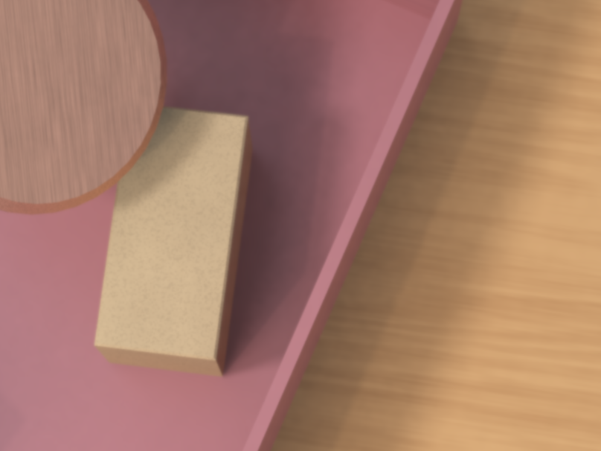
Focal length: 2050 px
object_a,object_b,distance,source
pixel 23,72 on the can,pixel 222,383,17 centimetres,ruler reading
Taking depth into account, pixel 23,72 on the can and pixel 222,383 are 17 centimetres apart.
